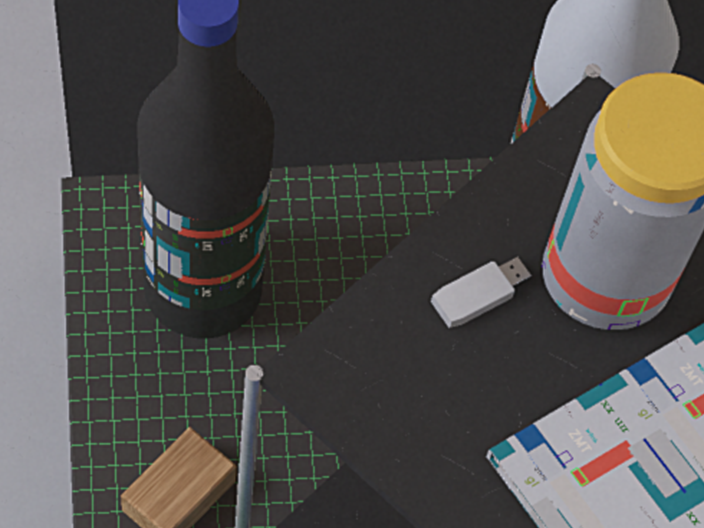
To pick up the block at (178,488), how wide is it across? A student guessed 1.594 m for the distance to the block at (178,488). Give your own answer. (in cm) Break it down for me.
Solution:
Depth ≈ 113.9 cm
Opposite edges: (154, 462), (203, 512)
Size in pixels = √((203 - 154)² + (512 - 462)²) = 70 px
Focal length ≈ 1910 px
Actual size = depth · size in pixels / focal length = 113.9 · 70 / 1910 = 4.2 cm
